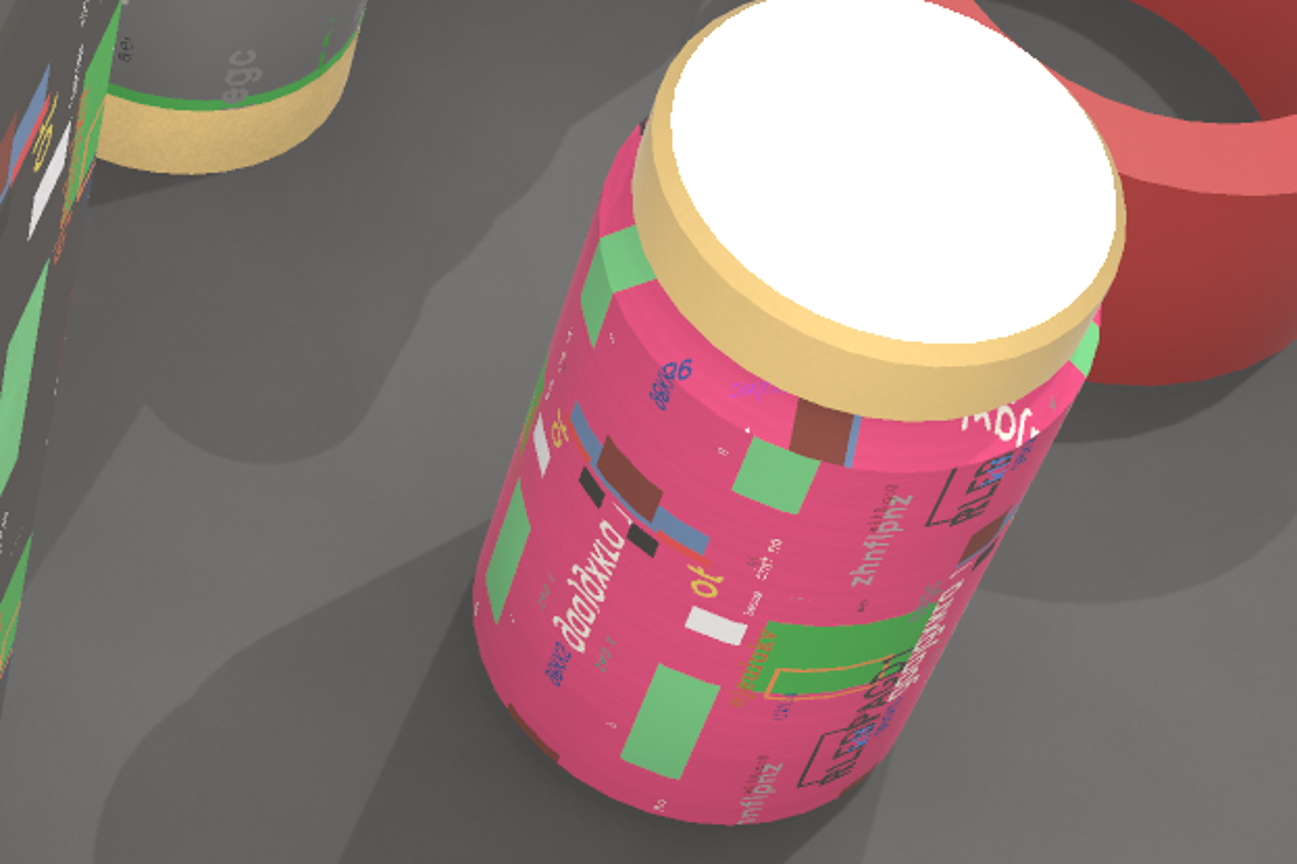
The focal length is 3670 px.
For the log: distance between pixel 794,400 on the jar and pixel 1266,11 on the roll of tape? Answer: 20.9 cm
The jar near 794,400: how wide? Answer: 6.4 cm
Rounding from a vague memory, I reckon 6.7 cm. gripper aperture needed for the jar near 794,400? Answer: 6.4 cm
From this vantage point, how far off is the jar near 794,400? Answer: 44.7 cm
